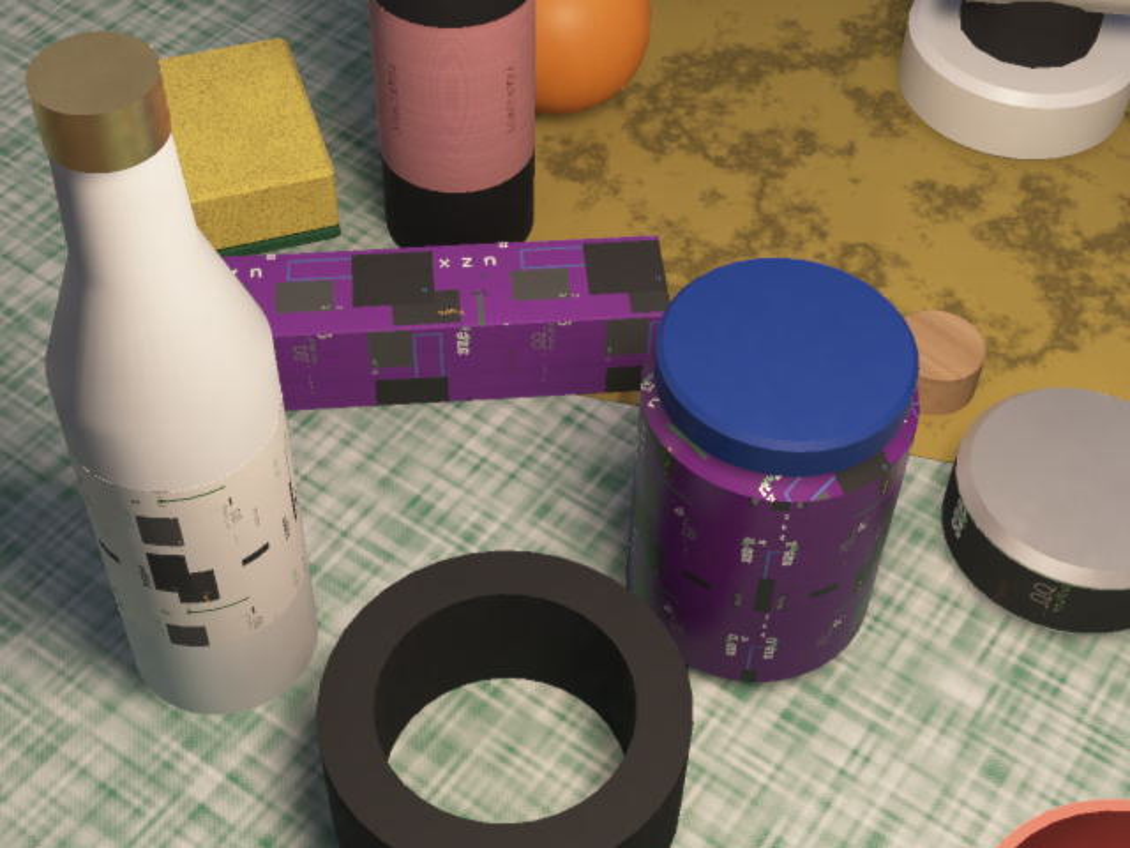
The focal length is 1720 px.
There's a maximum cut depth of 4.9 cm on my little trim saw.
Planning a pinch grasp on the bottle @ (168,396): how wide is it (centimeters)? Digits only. 5.8
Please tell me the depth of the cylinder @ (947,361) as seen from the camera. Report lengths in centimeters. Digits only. 62.1
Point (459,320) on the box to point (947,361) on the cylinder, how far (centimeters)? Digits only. 17.6
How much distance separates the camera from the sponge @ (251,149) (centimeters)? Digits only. 66.7
